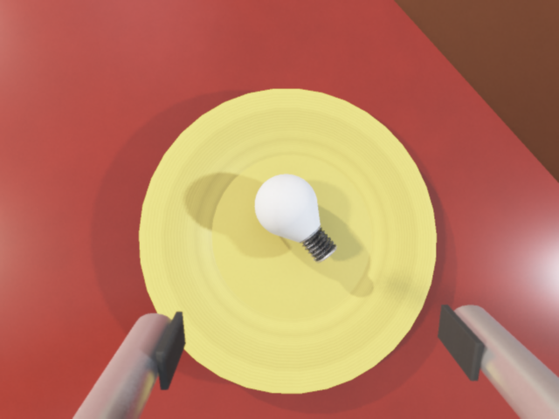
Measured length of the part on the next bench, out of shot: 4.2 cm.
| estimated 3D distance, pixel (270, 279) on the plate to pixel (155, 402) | 9.8 cm |
